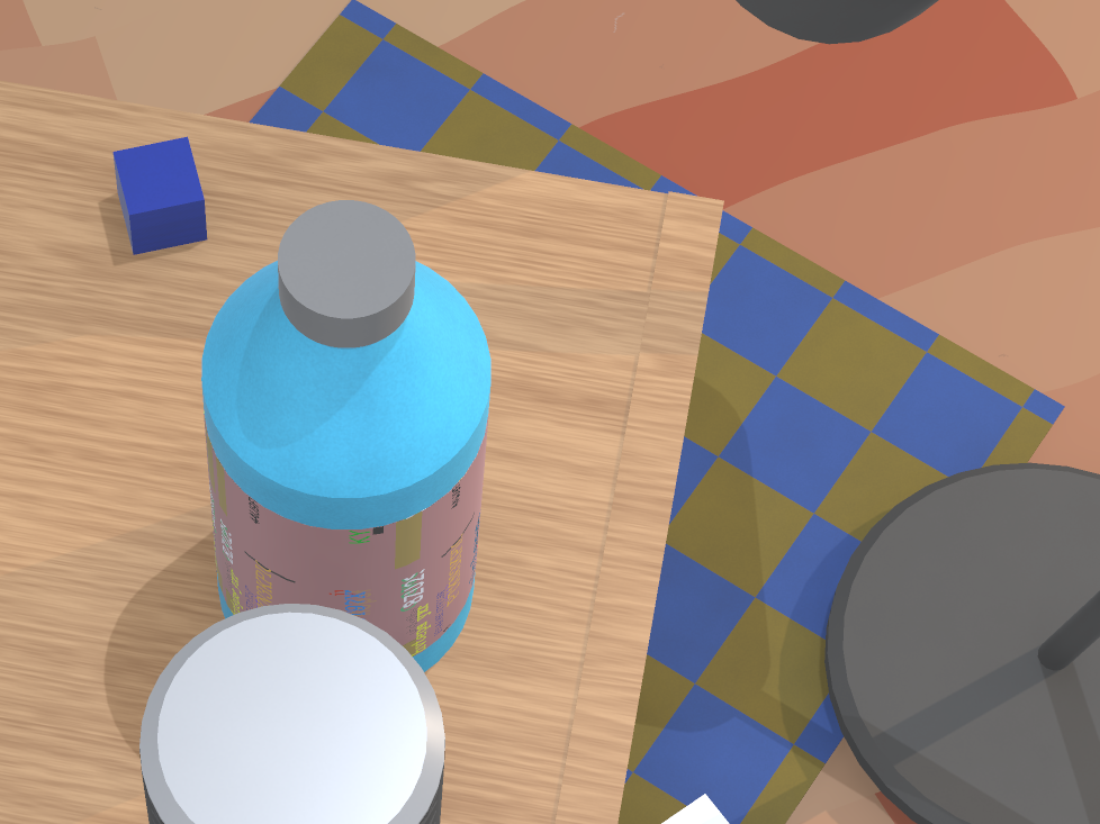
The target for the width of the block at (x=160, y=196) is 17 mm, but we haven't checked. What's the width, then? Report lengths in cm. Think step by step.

Depth ≈ 88.8 cm
Edge pixels: (121, 203), (200, 187)
Size in the image = √((200 - 121)² + (203 - 187)²) = 81 px
Focal length ≈ 3300 px
Actual size = depth · size in the image / focal length = 88.8 · 81 / 3300 = 2.2 cm
